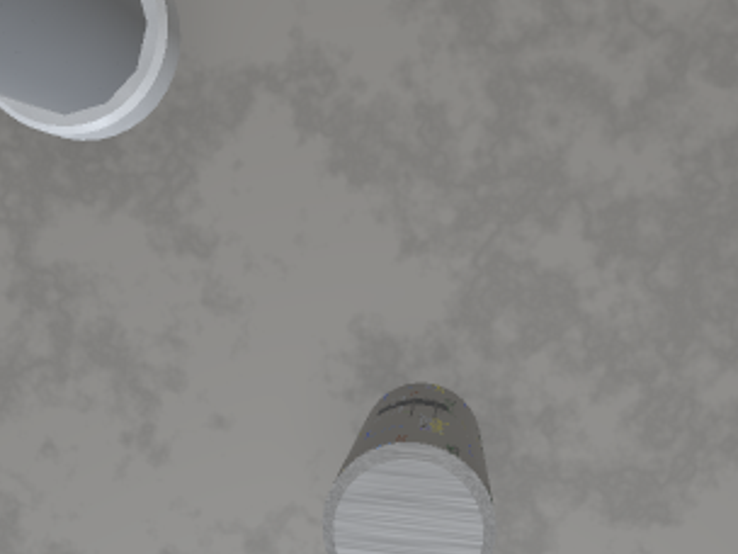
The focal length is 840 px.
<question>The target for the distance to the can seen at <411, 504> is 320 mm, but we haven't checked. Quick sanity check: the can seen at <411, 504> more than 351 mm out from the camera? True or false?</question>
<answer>false</answer>
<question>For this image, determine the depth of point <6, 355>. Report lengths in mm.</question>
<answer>394</answer>
